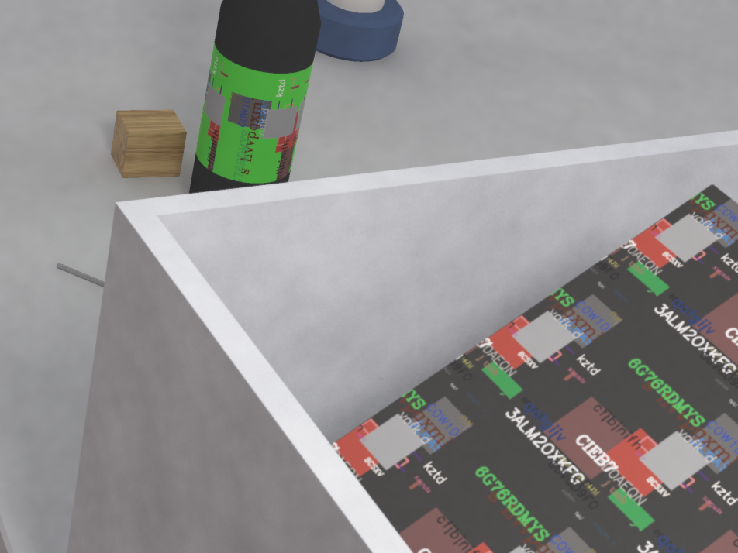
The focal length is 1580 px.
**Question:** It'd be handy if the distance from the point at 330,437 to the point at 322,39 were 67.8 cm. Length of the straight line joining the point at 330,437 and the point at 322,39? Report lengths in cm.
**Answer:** 57.7 cm

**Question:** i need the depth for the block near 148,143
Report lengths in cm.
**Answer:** 99.9 cm

